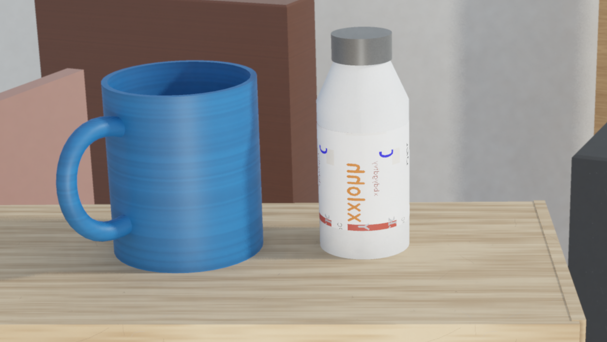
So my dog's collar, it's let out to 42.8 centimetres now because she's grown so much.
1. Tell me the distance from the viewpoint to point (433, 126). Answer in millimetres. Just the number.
3436
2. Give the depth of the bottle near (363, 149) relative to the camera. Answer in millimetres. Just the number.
643
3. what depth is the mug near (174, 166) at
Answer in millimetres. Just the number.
634
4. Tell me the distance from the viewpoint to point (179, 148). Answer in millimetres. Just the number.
631
